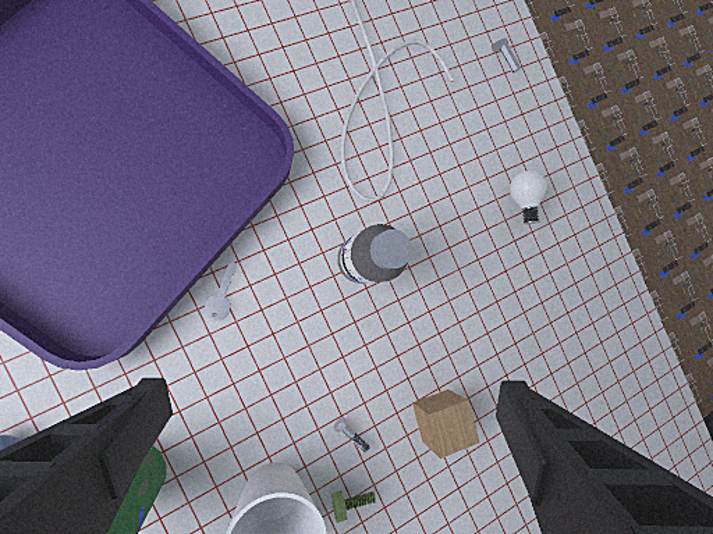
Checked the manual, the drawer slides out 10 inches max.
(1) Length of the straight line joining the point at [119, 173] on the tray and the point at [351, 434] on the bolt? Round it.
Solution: 13 inches.
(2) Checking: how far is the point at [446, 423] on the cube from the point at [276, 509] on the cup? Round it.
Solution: 7 inches.
